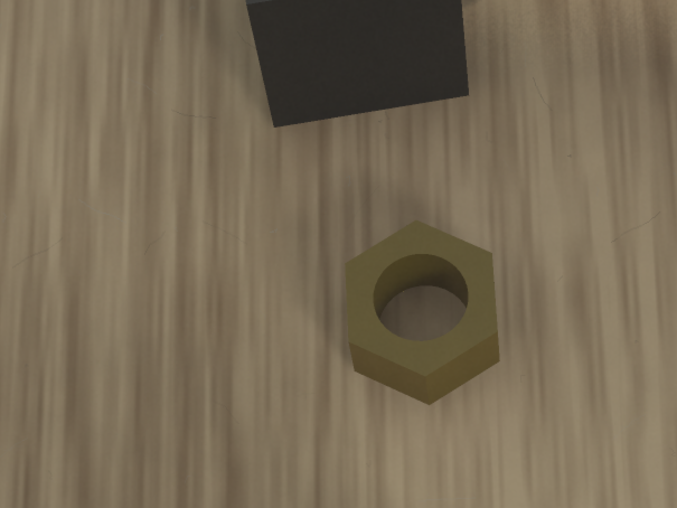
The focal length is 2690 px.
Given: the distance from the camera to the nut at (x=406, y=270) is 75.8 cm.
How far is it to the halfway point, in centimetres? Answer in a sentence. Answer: That comes to 37.9 cm.
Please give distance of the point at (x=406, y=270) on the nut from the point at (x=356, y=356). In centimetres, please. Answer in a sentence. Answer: It comes to 3 cm.
